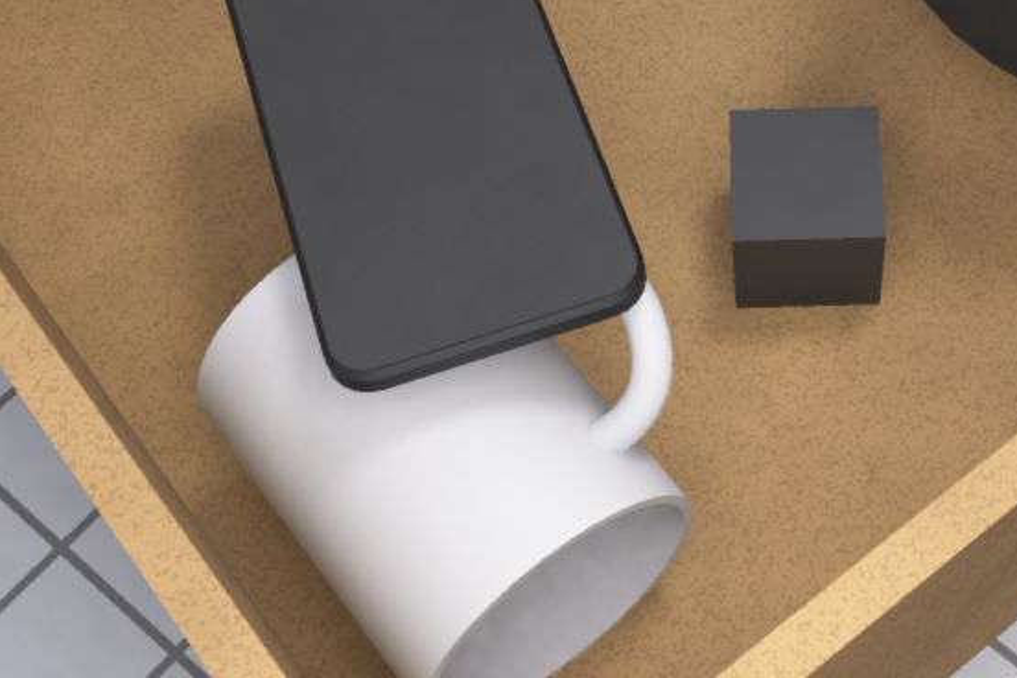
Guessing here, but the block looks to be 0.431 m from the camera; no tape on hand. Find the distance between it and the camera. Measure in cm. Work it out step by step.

True span ≈ 4.1 cm
Edge pixels: (733, 209), (884, 204)
Span in the image = √((884 - 733)² + (209 - 204)²) = 151 px
Focal length ≈ 1900 px
Distance = focal length × true span / span in the image = 1900 × 4.1 / 151 = 51.6 cm
